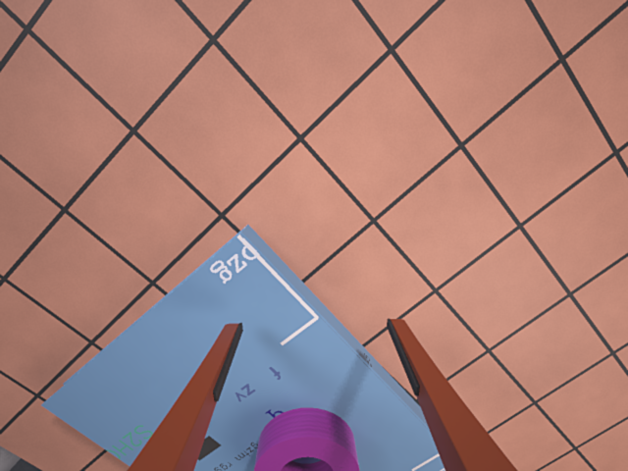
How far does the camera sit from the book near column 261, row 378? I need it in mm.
roughly 172 mm

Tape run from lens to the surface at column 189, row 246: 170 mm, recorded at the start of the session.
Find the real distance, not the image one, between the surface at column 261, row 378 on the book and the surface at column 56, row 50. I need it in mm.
roughly 199 mm

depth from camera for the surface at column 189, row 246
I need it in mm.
170 mm

